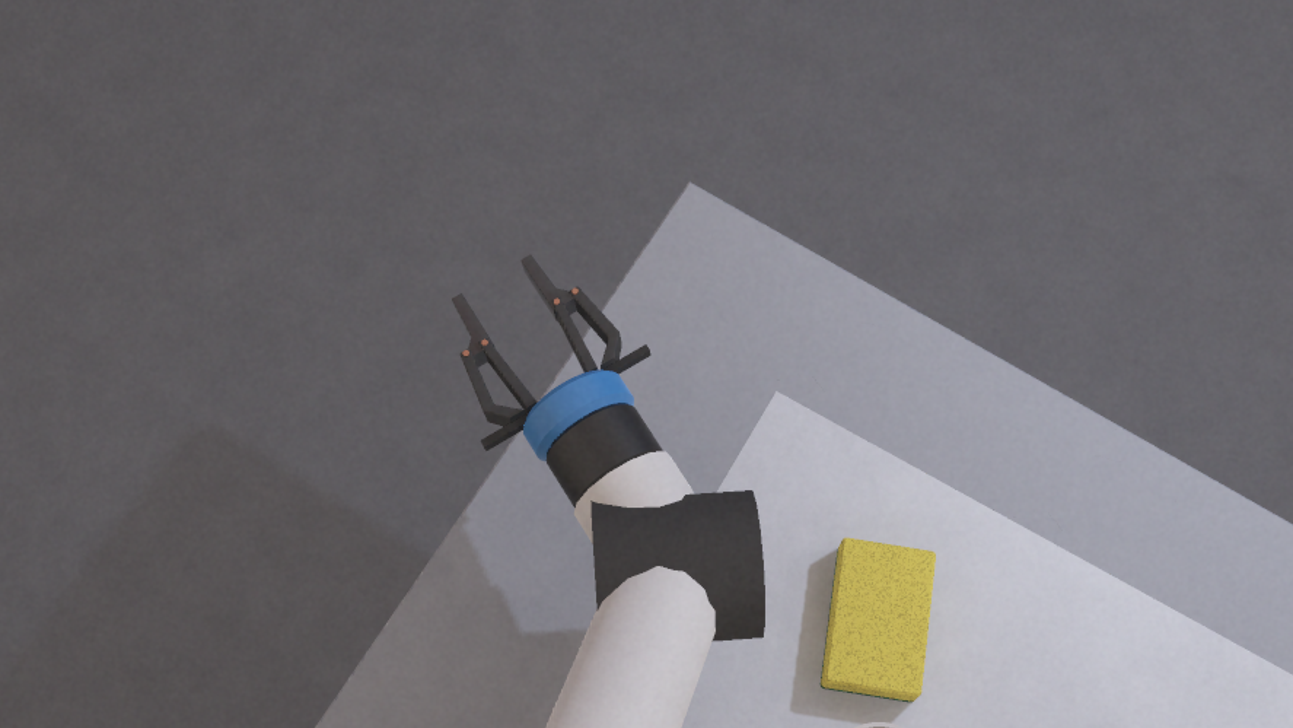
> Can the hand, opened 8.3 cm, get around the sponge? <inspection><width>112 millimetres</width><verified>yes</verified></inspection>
no
